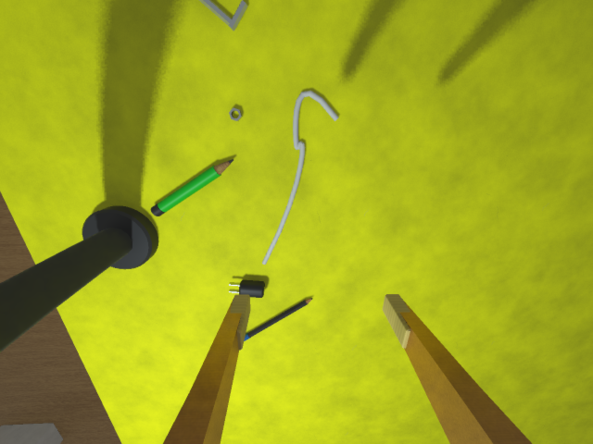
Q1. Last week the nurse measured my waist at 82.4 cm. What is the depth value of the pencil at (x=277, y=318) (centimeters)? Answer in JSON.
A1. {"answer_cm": 37.5}

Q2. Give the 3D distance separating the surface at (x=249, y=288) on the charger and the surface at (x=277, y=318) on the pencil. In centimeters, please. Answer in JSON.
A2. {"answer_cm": 8.1}

